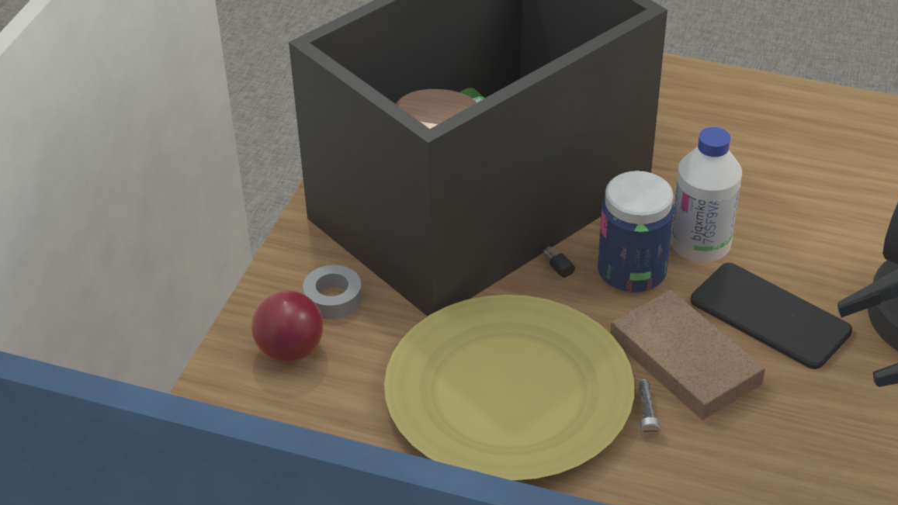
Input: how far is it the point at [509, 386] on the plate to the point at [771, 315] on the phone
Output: Approx. 0.27 m
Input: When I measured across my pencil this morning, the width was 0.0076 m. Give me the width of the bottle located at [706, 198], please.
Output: Approx. 0.06 m
